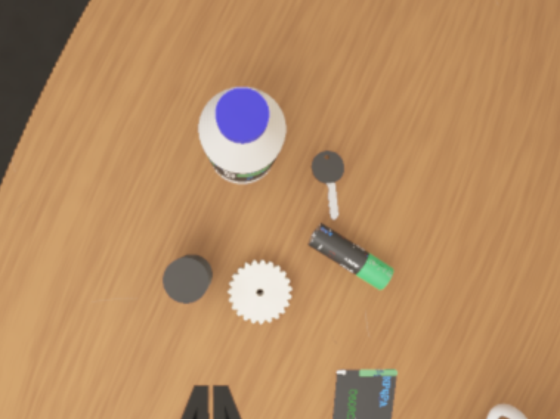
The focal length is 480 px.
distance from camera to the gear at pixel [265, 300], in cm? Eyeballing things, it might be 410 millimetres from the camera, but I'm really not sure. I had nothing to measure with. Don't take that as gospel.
about 36.7cm
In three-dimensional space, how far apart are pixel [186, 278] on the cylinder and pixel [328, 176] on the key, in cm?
about 14cm
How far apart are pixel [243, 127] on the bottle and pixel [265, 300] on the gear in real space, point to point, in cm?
about 15.8cm
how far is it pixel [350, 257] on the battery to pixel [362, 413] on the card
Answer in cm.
about 14cm
